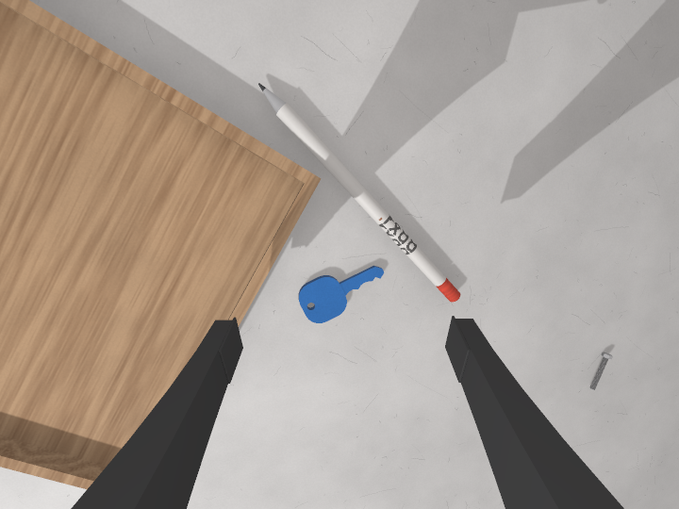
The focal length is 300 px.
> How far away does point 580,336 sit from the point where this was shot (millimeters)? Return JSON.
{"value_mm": 189}
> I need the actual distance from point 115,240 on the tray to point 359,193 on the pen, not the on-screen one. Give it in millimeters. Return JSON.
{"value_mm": 109}
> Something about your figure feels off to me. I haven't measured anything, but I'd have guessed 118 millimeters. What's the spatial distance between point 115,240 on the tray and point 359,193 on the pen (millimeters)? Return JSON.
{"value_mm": 109}
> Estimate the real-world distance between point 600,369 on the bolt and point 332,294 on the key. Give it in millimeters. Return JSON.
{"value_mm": 185}
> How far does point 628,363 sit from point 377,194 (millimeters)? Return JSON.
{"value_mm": 208}
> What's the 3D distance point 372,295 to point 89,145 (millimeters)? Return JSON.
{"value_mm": 141}
